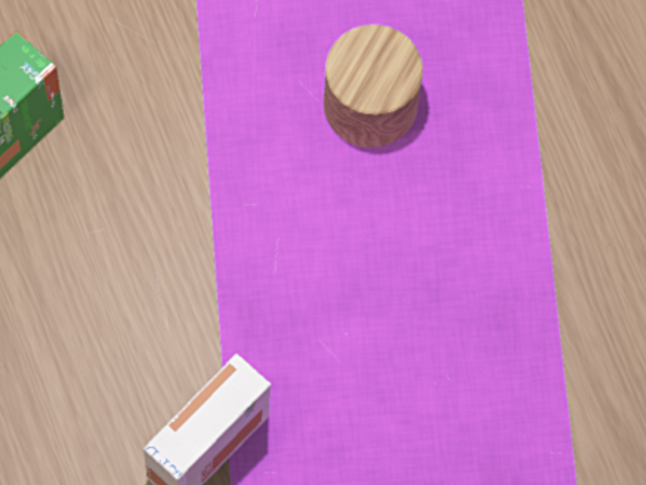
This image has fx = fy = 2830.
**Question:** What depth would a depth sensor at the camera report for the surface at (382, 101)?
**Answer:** 1.7 metres.

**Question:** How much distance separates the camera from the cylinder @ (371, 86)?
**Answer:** 1.7 metres.

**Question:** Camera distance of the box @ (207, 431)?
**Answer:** 1.62 metres.

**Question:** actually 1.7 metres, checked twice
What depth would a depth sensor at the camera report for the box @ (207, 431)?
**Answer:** 1.7 metres.

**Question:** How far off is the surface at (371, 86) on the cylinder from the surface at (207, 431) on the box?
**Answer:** 0.25 metres.

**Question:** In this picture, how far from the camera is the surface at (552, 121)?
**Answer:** 1.85 metres.

